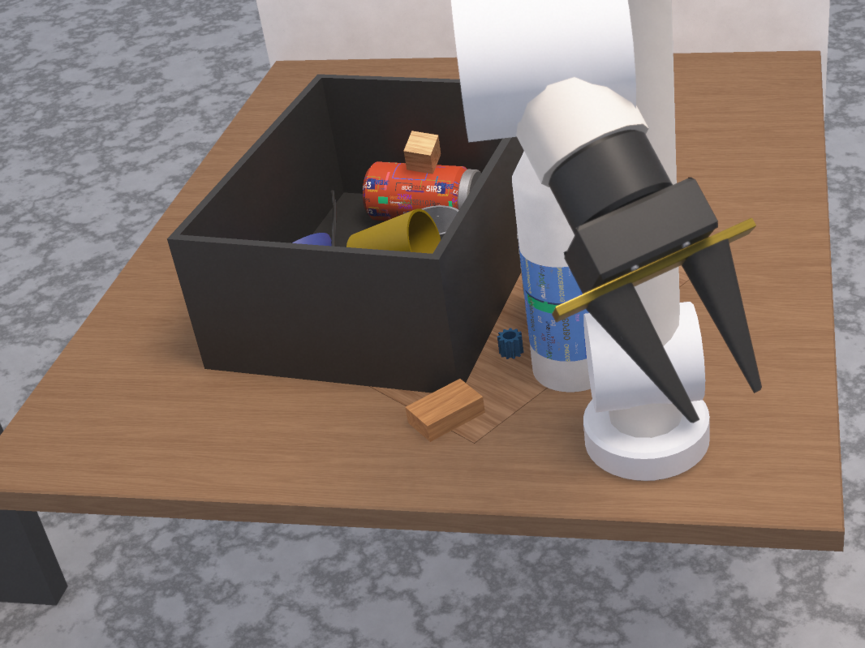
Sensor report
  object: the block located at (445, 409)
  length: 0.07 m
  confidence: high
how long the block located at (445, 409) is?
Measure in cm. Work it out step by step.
Actual size = 7.0 cm, as given
So the length is 7.0 cm.
